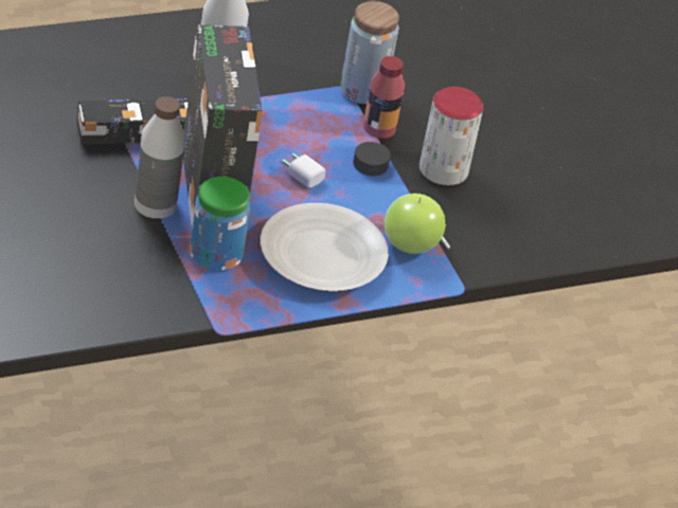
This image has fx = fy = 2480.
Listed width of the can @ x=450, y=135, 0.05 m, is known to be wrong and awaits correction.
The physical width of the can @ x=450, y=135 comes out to 0.06 m.
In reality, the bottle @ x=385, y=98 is 0.04 m wide.
